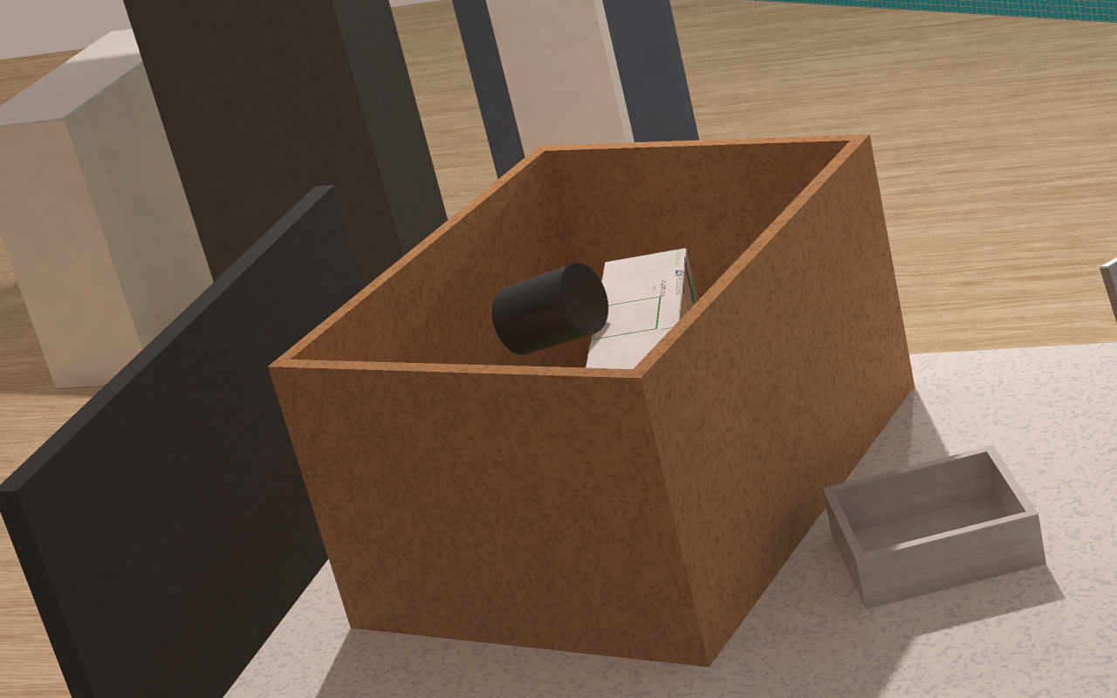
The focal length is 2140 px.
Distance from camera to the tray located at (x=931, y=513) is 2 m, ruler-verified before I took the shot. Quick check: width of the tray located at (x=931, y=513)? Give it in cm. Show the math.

Distance = 200.0 cm (given)
Endpoints: (838, 550), (1029, 502)
Size in pixels = √((1029 − 838)² + (550 − 502)²) = 197 px
Physical size = distance × size in pixels ÷ focal length = 200.0 × 197 ÷ 2140 = 18.4 cm
